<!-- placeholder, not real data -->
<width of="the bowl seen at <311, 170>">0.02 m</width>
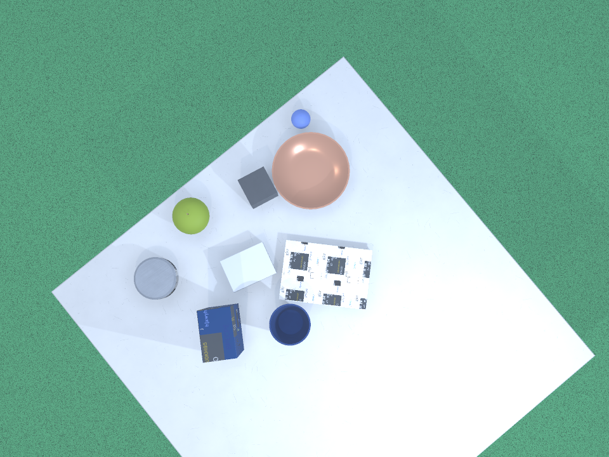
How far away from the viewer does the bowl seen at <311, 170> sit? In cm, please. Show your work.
Real size ≈ 15.6 cm
Edges: (283, 143), (337, 197)
Size in the image = √((337 - 283)² + (197 - 143)²) = 76 px
Focal length ≈ 690 px
Depth = focal length · real size / size in the image = 690 · 15.6 / 76 = 141.6 cm
